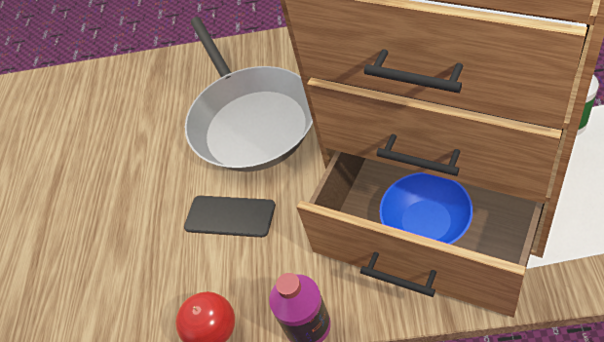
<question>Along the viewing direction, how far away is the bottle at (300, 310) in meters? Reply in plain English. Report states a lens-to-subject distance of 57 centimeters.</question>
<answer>The distance between the lens and the bottle at (300, 310) is 0.57 meters.</answer>
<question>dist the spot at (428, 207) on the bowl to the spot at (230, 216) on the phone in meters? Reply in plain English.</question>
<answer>A string stretched from the spot at (428, 207) on the bowl to the spot at (230, 216) on the phone would measure 0.244 meters.</answer>
